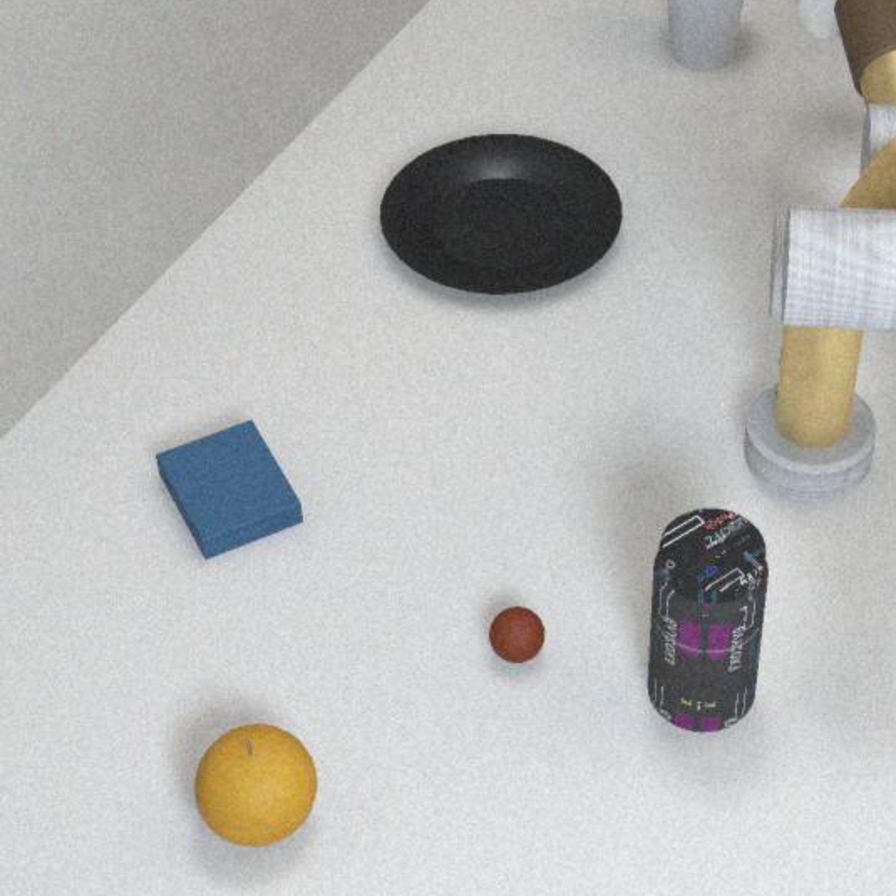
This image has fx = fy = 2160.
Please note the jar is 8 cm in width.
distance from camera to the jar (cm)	153.4
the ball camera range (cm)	165.1
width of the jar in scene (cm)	8
